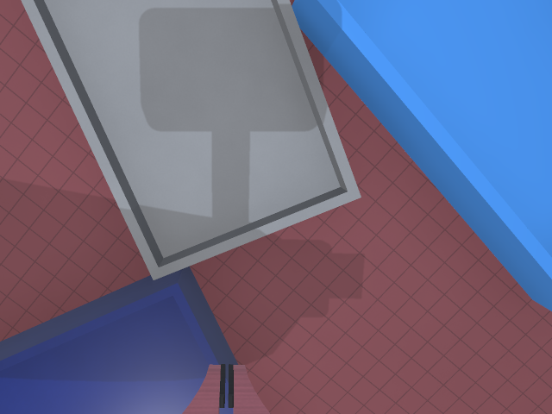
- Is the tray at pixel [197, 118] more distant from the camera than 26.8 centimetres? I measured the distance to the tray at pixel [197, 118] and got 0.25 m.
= nope
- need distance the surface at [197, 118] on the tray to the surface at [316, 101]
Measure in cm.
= 6.6
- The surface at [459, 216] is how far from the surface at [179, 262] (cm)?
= 16.7
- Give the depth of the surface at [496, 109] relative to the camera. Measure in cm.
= 26.4
